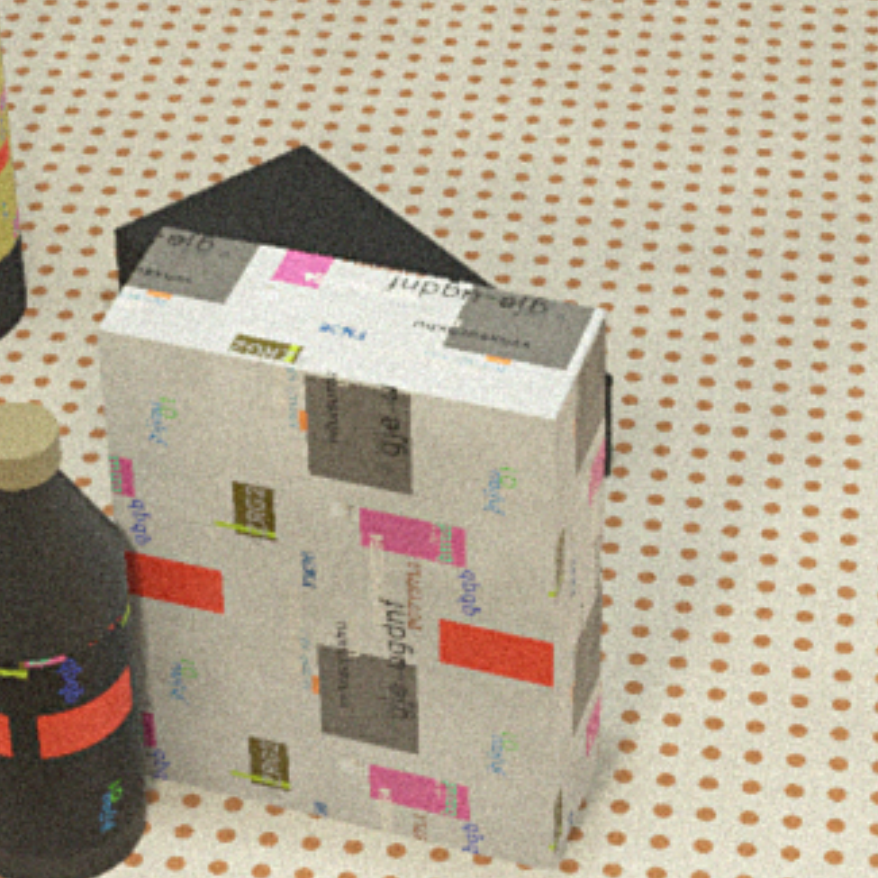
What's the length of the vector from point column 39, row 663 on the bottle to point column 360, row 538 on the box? approx 116 millimetres
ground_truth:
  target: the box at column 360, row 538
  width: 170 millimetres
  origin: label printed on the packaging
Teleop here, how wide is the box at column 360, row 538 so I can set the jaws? 170 millimetres wide.
